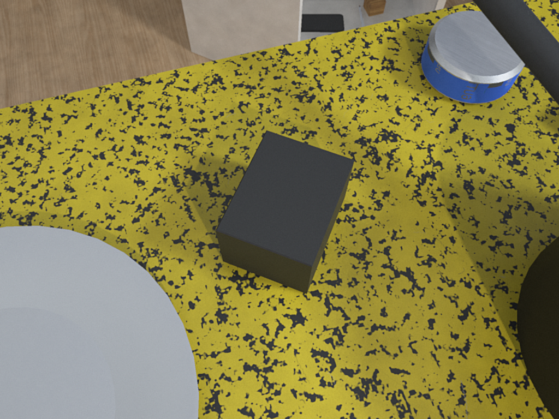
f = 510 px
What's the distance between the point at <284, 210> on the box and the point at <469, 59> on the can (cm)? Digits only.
22.4
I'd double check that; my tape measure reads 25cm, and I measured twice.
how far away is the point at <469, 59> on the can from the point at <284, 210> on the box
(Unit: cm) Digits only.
25
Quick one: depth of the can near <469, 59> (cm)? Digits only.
48.3
